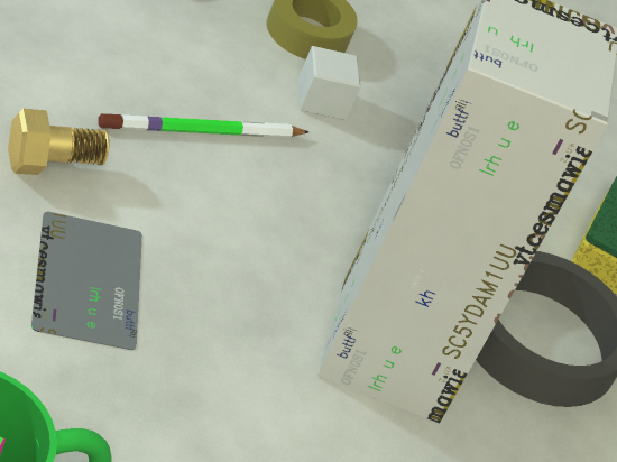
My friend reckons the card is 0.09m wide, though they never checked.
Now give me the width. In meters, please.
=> Roughly 0.053m
